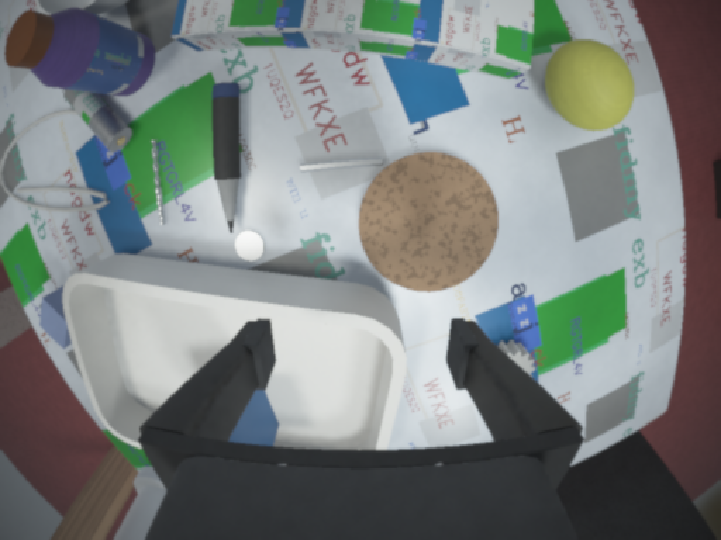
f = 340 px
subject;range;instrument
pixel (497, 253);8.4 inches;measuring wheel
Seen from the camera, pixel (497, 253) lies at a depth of 8.4 inches.
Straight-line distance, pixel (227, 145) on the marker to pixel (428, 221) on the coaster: 5.1 inches.
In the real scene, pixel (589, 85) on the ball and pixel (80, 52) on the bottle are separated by 10.4 inches, point to point.
